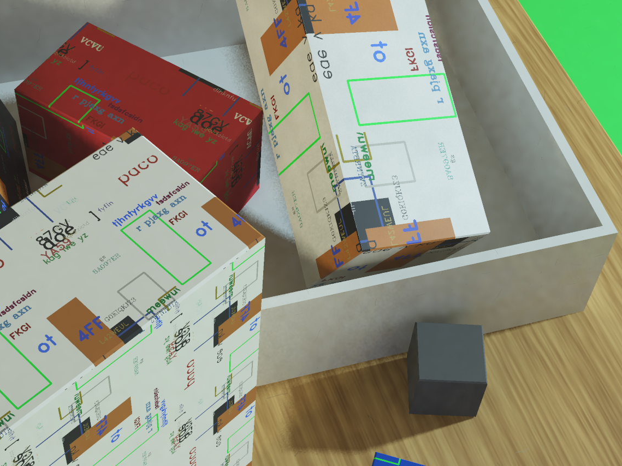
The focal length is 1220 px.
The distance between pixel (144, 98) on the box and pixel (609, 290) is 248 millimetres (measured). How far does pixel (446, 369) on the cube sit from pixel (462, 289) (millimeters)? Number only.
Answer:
37
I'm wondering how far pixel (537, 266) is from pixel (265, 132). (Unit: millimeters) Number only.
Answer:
177
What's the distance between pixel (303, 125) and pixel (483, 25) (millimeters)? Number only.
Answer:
145
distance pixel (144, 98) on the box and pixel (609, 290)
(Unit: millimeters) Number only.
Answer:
248
